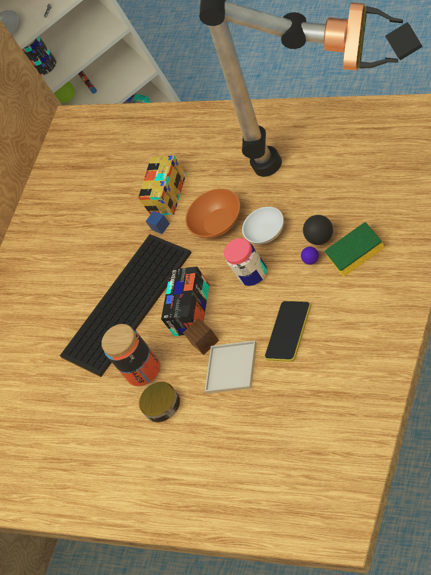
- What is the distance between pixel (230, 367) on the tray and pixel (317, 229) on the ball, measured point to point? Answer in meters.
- 0.36 m
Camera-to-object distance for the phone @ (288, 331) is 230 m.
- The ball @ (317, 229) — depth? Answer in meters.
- 3.69 m
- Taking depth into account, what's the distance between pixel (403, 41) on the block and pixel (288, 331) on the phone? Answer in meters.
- 0.66 m
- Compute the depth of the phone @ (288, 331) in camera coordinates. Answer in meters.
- About 3.63 m, going by the photo. Is 230 m a typo?
